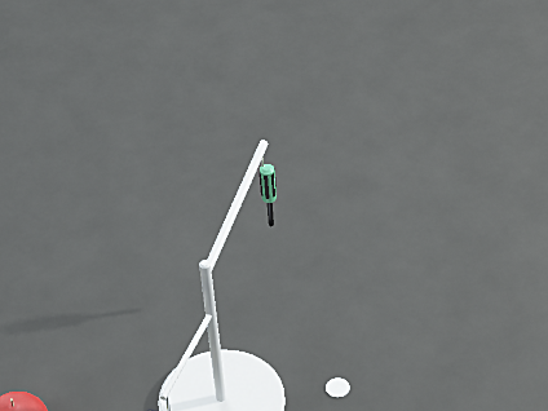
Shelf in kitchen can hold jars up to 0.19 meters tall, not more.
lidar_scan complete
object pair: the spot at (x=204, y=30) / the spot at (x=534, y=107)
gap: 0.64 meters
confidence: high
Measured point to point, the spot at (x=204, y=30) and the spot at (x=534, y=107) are 0.64 meters apart.
